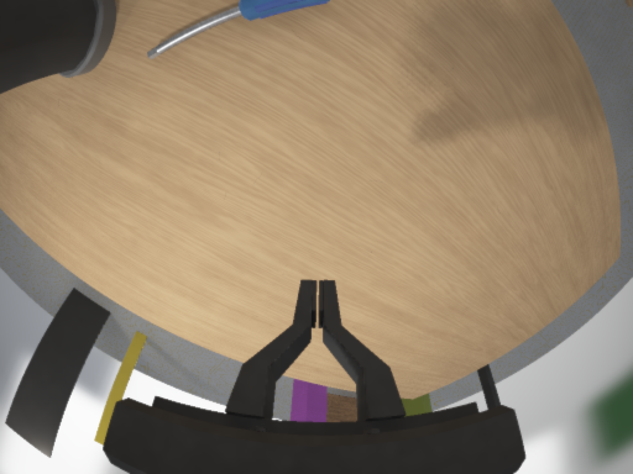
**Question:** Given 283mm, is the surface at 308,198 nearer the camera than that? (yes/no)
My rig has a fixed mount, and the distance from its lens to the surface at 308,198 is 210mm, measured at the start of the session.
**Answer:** Yes.

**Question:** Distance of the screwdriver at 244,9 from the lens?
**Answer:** 104mm.

